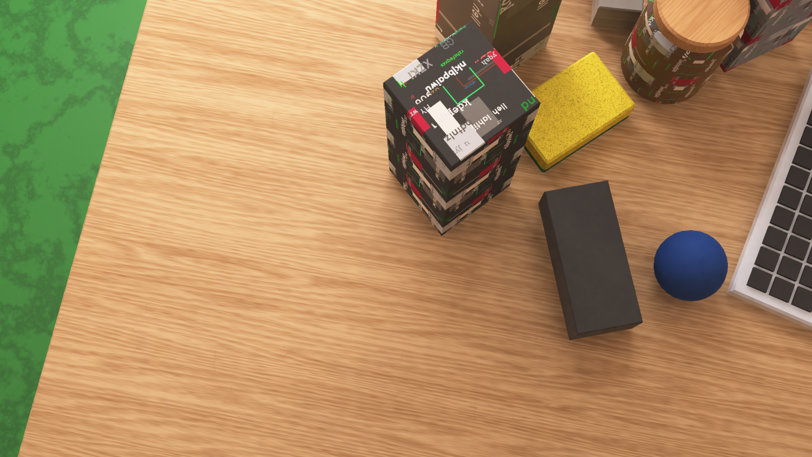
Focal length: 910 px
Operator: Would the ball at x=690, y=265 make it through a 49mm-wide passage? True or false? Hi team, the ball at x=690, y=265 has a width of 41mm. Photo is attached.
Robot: true
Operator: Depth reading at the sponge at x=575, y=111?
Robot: The depth is 563mm.
